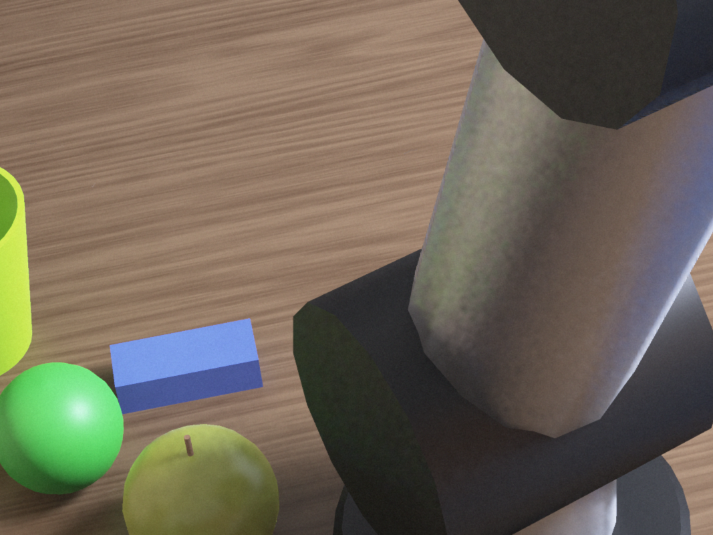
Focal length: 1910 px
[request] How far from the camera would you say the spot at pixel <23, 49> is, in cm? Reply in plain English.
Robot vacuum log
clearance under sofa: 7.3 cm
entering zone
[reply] Estimated at 108.4 cm.
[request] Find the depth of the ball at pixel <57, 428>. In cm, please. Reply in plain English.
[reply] Approximately 79.7 cm.
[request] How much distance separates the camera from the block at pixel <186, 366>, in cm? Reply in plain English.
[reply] Depth: 86.1 cm.
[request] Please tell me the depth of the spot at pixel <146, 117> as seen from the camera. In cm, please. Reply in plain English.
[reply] Somewhere near 102.7 cm.
